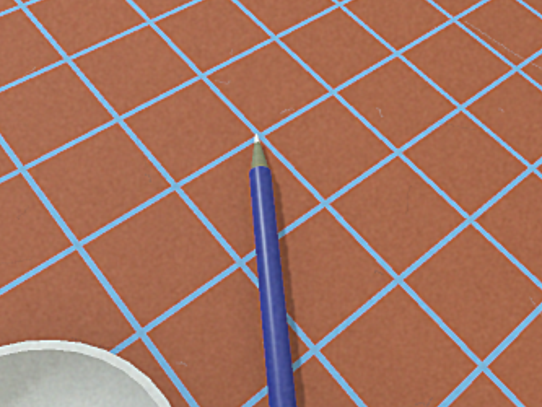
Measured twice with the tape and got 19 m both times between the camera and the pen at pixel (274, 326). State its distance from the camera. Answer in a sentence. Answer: 19 m can't be right. It looks like about 19 centimeters.
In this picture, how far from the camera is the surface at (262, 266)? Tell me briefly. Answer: 20.3 centimeters, roughly.
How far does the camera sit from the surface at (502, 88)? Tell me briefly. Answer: Roughly 26.8 centimeters from the viewpoint.
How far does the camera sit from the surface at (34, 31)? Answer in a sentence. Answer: Its depth is about 27.7 centimeters.
